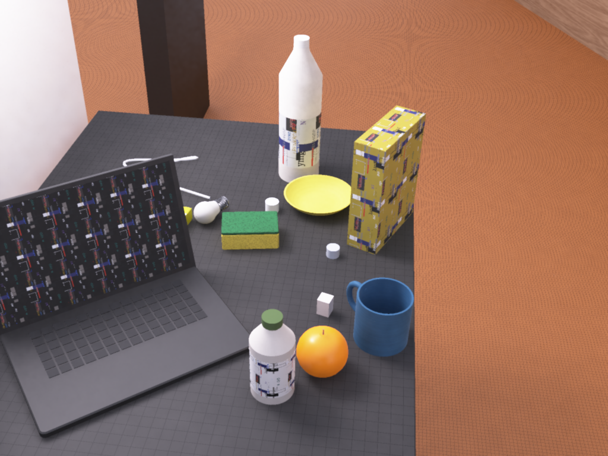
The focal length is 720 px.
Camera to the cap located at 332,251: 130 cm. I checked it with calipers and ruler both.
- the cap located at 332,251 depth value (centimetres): 130
